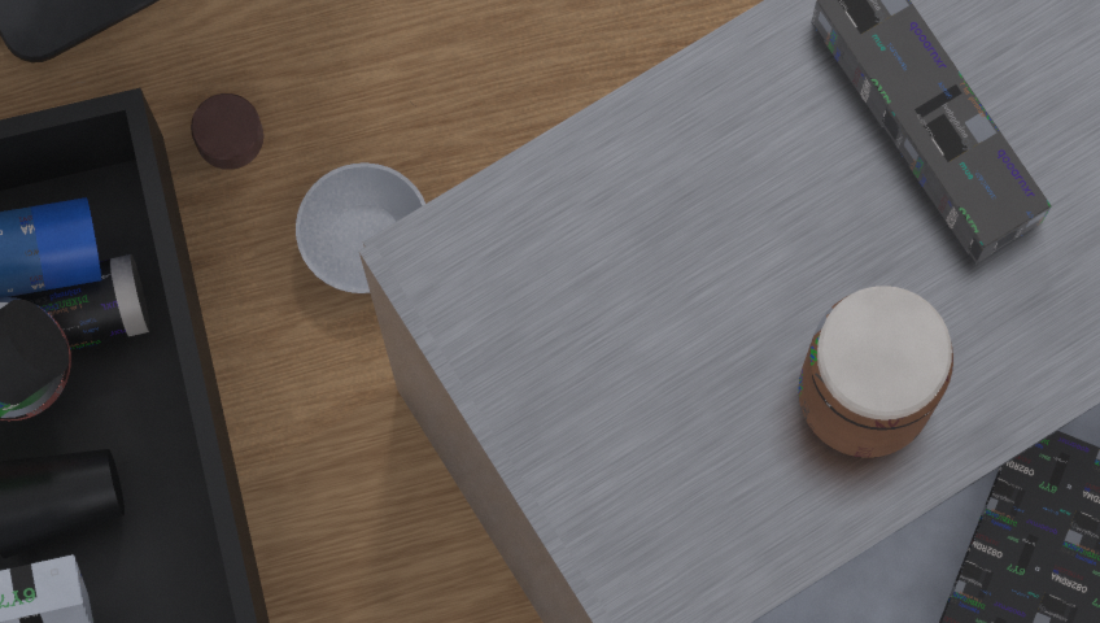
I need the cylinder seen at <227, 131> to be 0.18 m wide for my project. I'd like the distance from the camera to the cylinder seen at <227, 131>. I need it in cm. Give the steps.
Physical span ≈ 5.0 cm
Edge pixels: (195, 145), (258, 117)
Span in the image = √((258 - 195)² + (145 - 117)²) = 69 px
Focal length ≈ 2970 px
Depth = focal length · physical span / span in the image = 2970 · 5.0 / 69 = 215.2 cm
